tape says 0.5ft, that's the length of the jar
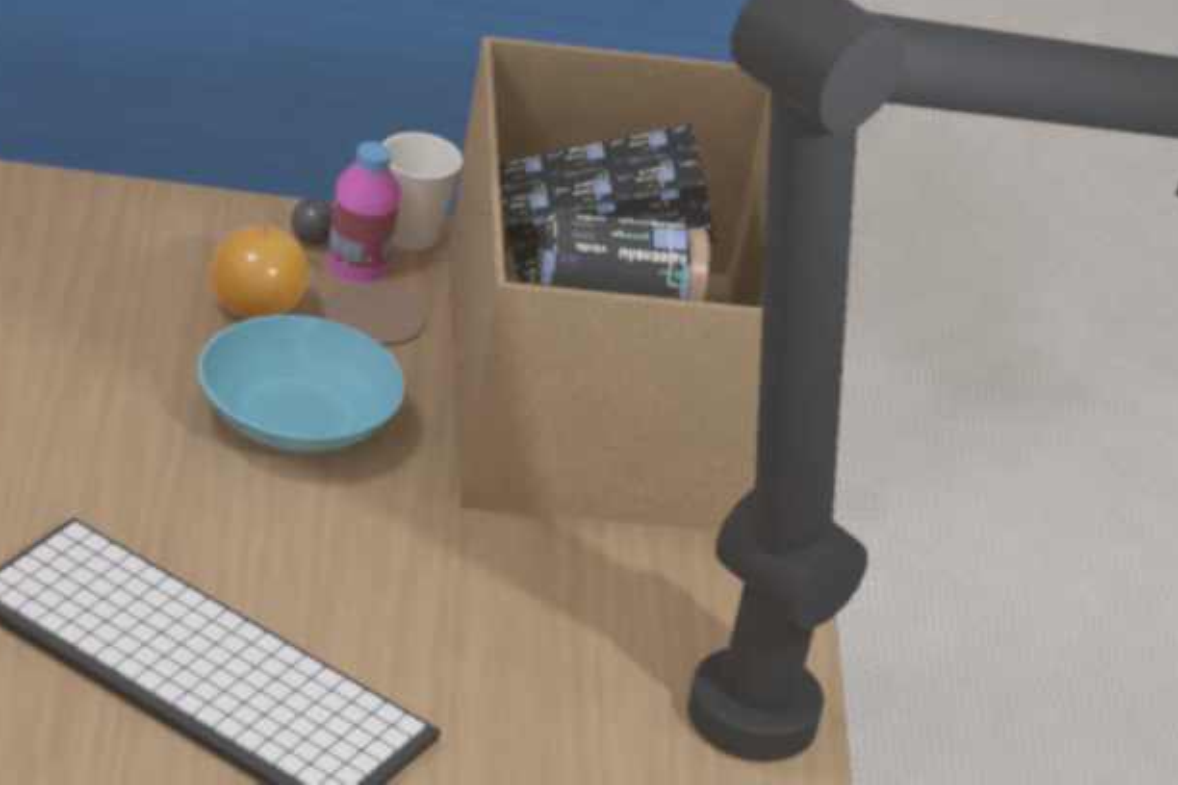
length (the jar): 0.5ft
